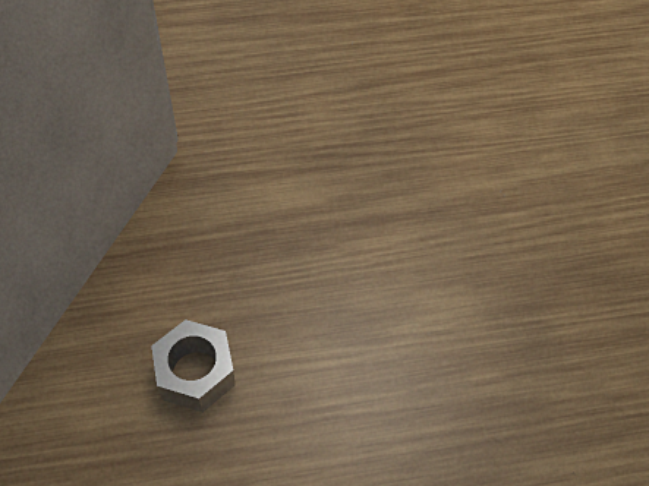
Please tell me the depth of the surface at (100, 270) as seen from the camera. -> 13.8 in
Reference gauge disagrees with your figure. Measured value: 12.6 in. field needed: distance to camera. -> 12.6 in
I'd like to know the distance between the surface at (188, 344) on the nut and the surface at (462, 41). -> 8.9 in
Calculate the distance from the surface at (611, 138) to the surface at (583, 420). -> 5.9 in
